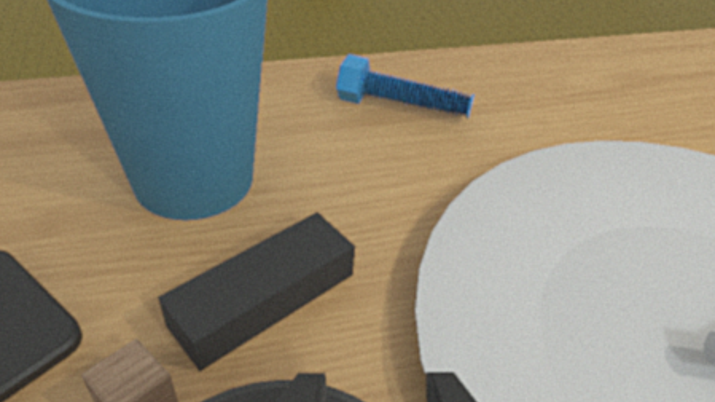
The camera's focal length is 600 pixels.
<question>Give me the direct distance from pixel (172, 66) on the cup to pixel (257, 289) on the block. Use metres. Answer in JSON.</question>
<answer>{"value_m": 0.092}</answer>
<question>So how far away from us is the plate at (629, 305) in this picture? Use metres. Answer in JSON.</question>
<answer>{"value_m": 0.268}</answer>
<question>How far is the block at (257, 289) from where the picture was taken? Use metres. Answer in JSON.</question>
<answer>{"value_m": 0.243}</answer>
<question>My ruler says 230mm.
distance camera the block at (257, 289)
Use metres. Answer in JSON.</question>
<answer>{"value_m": 0.23}</answer>
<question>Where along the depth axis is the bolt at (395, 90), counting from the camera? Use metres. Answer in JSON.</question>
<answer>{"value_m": 0.345}</answer>
